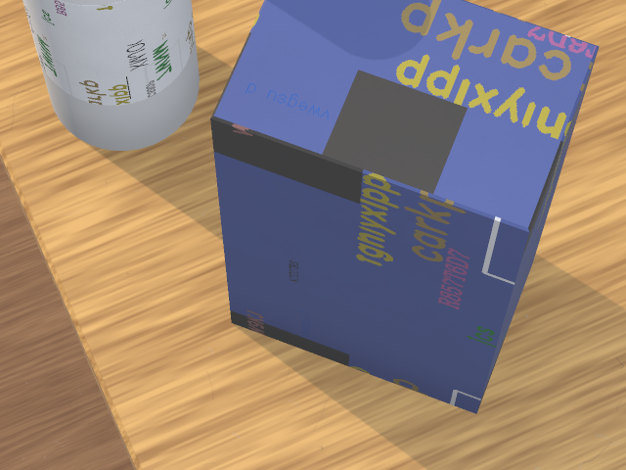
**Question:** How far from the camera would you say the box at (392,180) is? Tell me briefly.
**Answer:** 540 mm from the camera.

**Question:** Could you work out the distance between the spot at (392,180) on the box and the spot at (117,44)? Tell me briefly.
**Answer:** Looks like 158 mm.

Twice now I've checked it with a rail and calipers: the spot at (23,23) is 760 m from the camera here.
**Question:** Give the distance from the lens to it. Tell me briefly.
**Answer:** Roughly 759 mm. The 760 m figure must have the wrong number or unit.

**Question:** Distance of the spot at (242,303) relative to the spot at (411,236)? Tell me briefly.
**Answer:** 130 mm or so.

